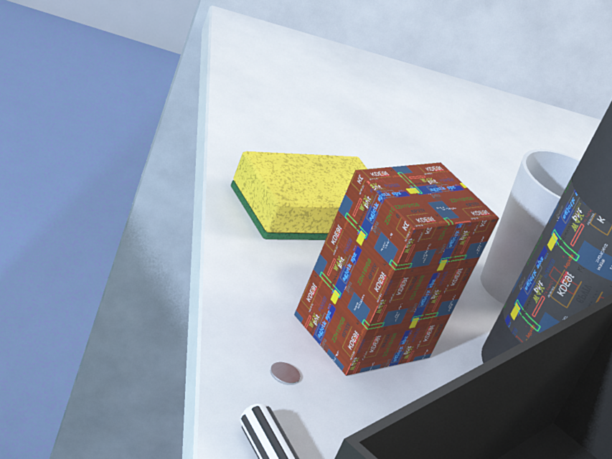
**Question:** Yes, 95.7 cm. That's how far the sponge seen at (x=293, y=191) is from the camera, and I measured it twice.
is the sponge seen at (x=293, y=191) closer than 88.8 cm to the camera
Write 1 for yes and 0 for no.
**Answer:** 0

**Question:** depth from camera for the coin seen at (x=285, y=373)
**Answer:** Relative to the camera, the coin seen at (x=285, y=373) sits at a depth of 83.7 cm.

